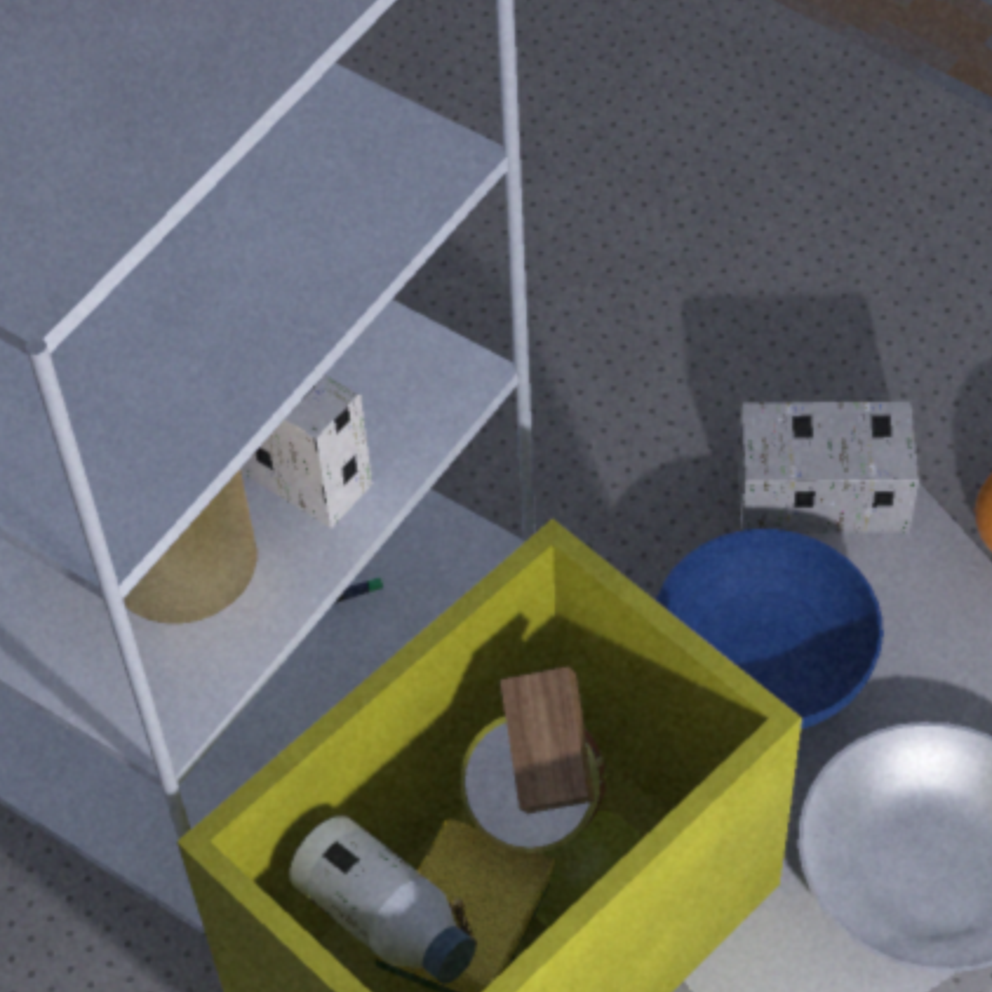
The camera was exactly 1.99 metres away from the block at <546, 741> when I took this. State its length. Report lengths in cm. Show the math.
Distance ≈ 199.0 cm (from the question)
Opposite edges: (537, 674), (557, 806)
Apparent size = √((557 − 537)² + (806 − 674)²) = 134 px
Focal length ≈ 2530 px
Real size = distance × apparent size / focal length = 199.0 × 134 / 2530 = 10.5 cm
